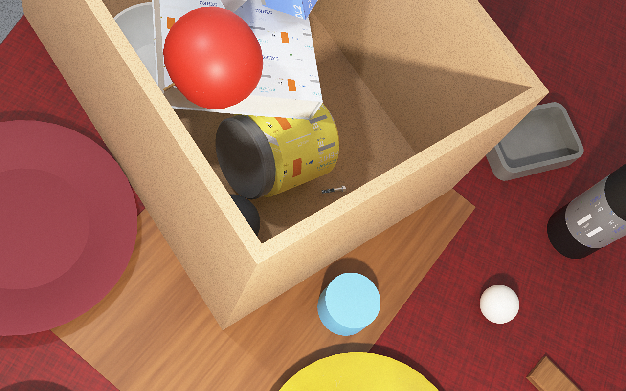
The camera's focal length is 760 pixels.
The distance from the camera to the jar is 70 cm.
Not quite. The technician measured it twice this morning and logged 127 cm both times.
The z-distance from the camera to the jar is 127 cm.
